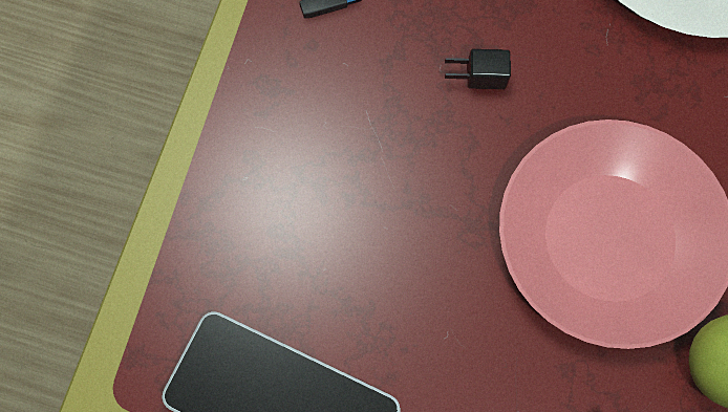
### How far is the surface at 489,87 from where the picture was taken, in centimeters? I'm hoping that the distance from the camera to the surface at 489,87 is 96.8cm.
75cm

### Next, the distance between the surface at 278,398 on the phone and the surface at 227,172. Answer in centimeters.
17.4cm

